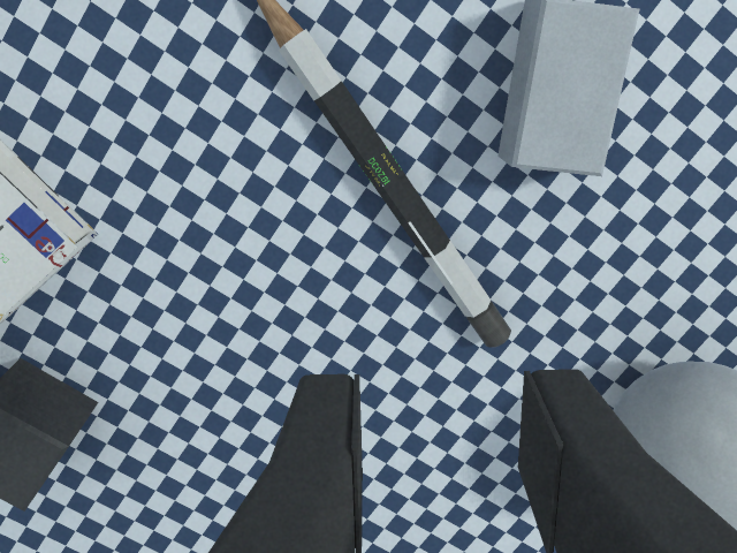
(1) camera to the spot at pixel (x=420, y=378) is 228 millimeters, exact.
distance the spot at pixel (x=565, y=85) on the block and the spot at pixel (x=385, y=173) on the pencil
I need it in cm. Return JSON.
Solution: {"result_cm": 5.4}
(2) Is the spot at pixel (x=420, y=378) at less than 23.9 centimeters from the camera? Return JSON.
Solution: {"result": true}
